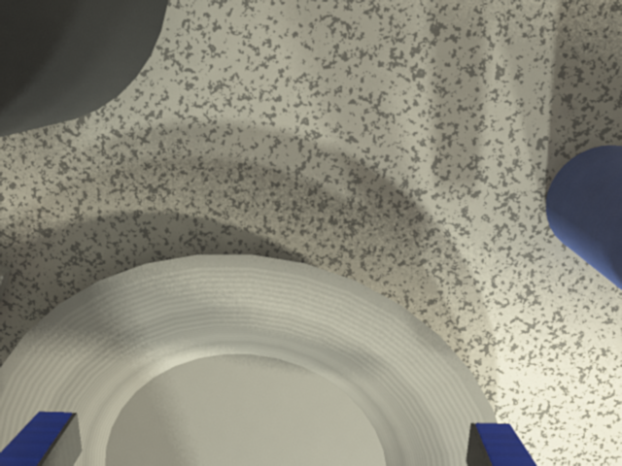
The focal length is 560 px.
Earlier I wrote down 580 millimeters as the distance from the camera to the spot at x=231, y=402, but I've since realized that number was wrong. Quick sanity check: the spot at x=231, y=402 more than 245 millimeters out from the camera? No.
